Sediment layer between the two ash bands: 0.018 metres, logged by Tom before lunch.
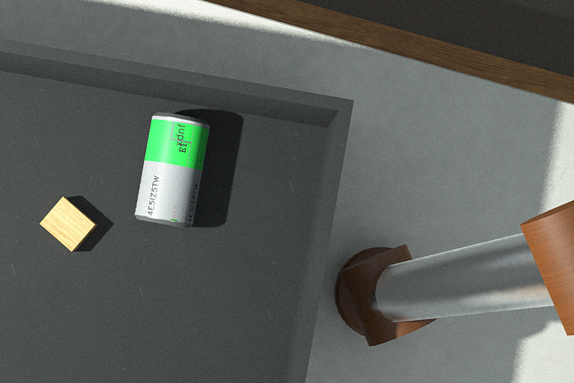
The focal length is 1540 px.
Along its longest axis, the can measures 0.12 metres.
